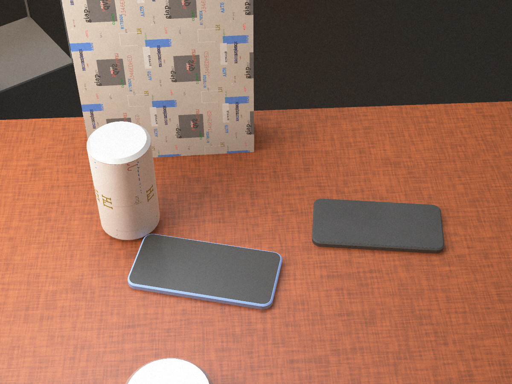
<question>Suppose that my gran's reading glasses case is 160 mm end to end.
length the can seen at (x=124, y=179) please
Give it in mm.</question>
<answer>133</answer>
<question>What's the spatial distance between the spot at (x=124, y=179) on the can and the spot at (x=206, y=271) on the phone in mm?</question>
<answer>130</answer>
